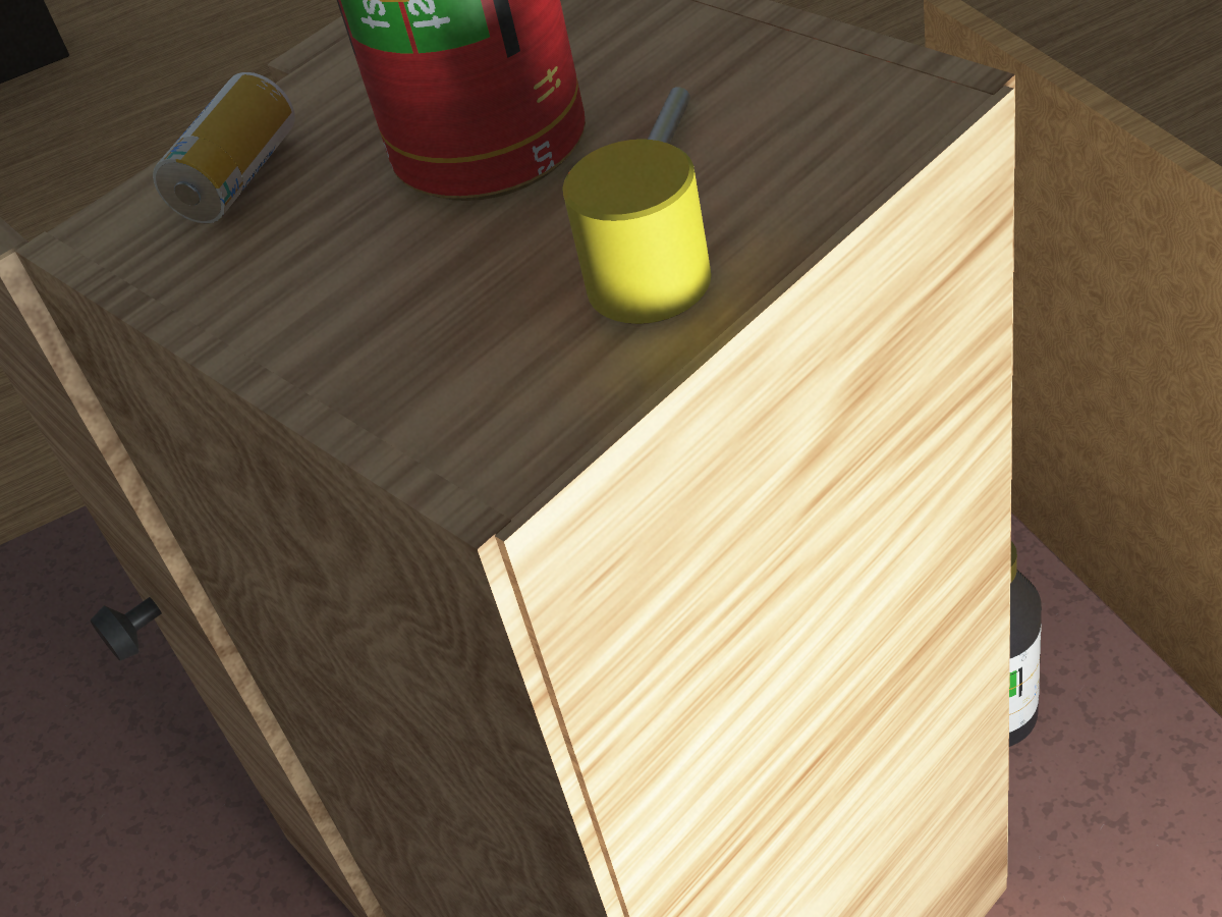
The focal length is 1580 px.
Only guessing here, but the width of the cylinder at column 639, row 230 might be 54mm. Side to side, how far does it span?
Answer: Roughly 36mm
